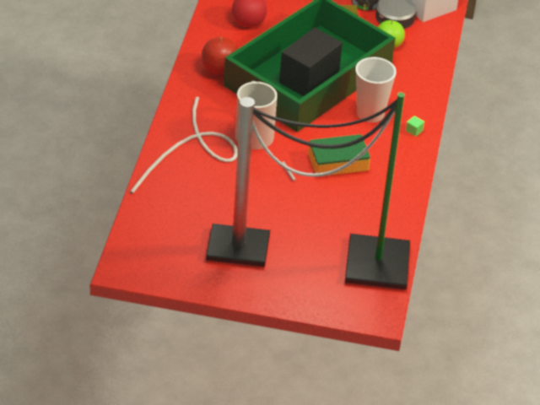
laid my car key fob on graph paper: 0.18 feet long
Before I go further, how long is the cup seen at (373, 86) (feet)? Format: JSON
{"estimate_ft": 0.4}
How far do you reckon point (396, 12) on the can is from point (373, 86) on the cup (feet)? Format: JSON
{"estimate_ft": 1.1}
